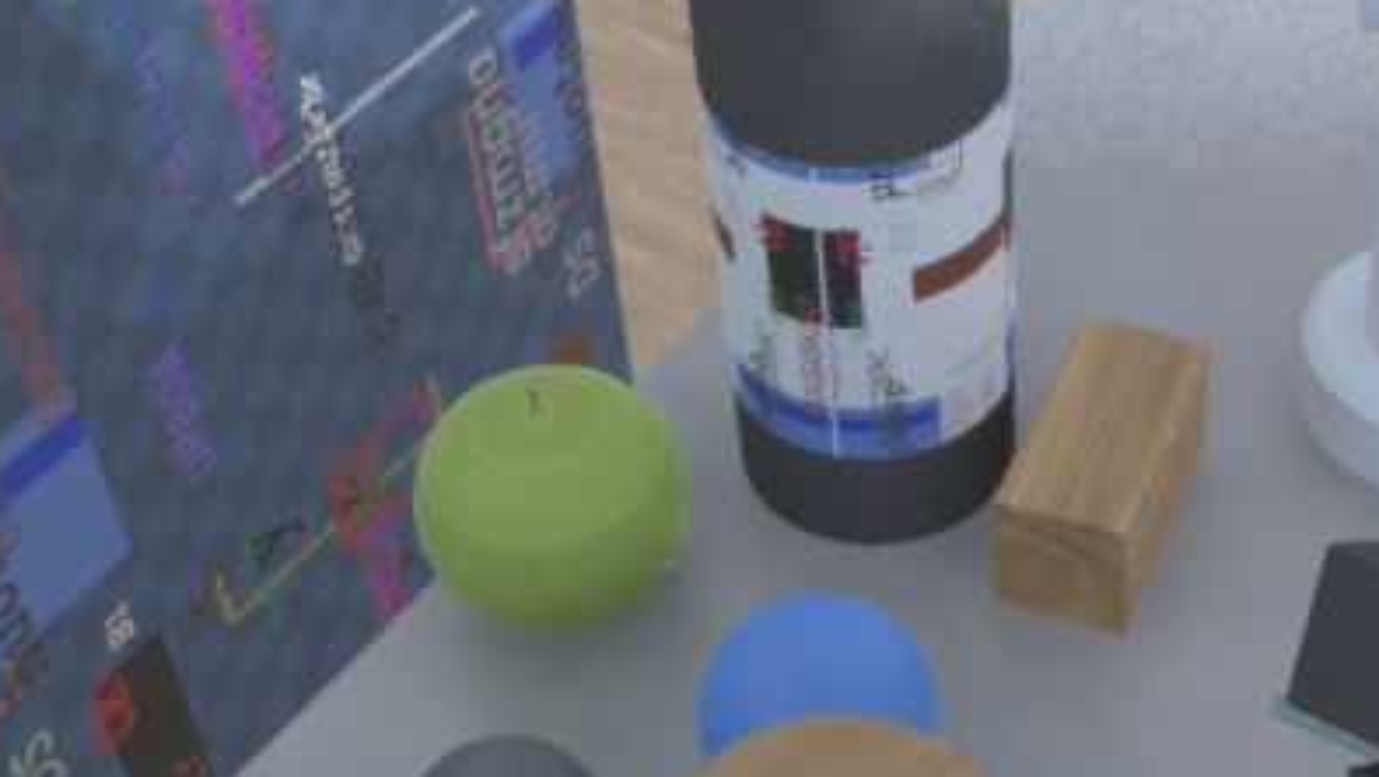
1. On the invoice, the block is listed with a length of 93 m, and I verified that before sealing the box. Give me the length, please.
I think there's been a mix-up: it looks like 93 millimeters, not 93 m.
